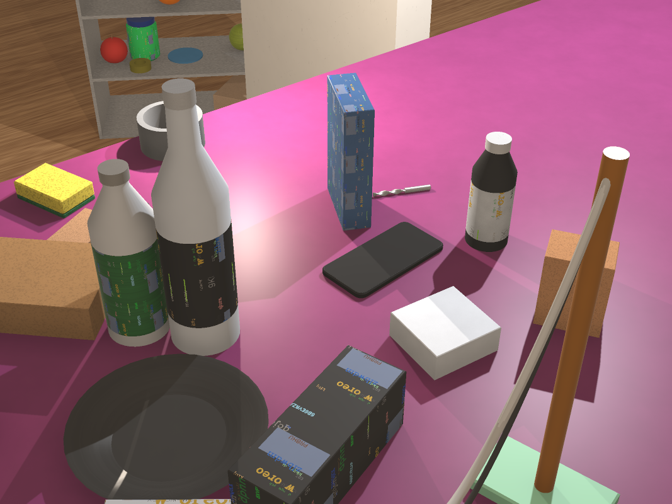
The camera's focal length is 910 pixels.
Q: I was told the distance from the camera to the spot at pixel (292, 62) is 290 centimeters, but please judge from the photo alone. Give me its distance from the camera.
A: 219.1 centimeters.
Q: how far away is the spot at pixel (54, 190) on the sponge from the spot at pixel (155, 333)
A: 30.9 centimeters.
